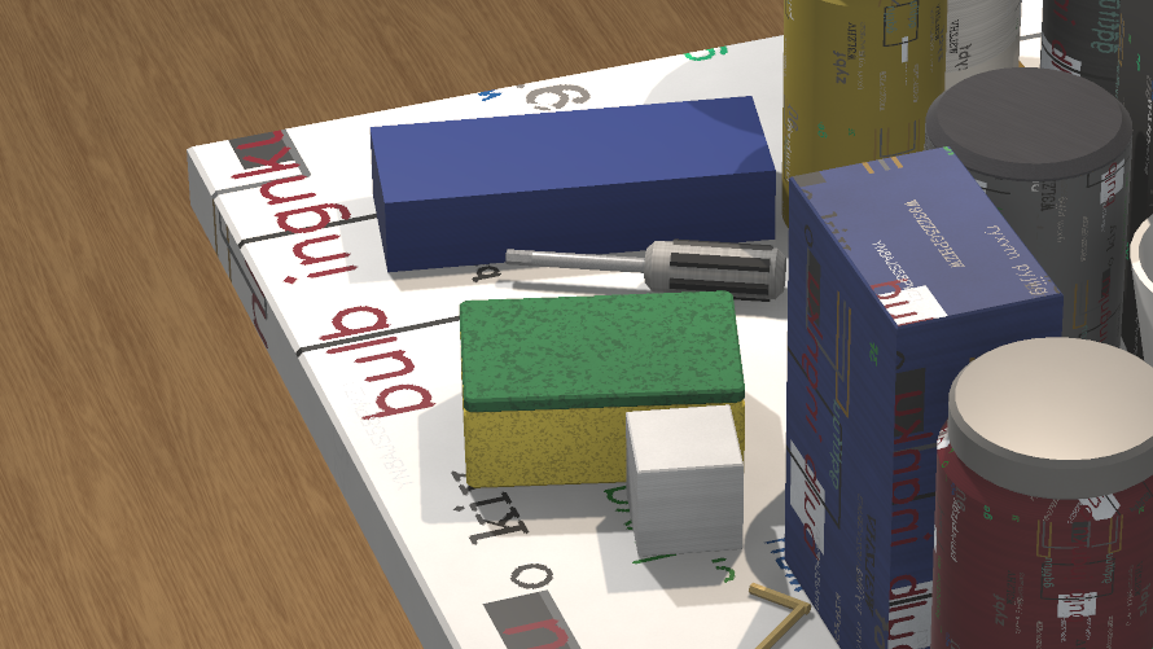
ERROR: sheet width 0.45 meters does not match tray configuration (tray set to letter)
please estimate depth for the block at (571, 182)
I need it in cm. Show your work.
Actual size: about 15.3 cm
Edges: (373, 200), (773, 166)
Size in the image = sqrt((773 - 373)^2 + (200 - 166)^2) = 401 px
Focal length: about 4930 px
Distance = focal length * actual size / size in the image = 4930 * 15.3 / 401 = 188.1 cm
